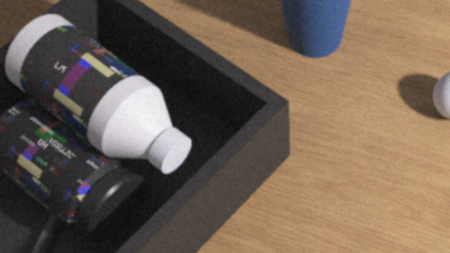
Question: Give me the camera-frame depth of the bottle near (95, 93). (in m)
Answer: 0.565 m

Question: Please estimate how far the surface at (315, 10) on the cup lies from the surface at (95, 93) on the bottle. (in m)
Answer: 0.191 m

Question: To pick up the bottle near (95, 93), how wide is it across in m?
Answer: 0.059 m

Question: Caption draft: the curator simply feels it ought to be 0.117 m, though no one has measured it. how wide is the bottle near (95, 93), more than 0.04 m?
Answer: yep

